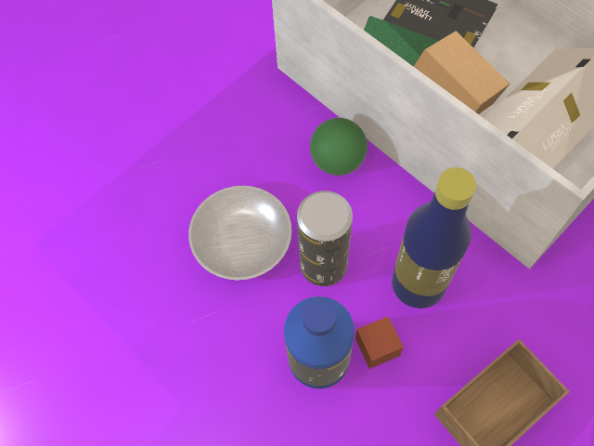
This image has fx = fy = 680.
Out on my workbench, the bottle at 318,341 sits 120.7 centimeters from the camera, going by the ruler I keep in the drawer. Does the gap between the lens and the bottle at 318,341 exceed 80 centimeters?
yes

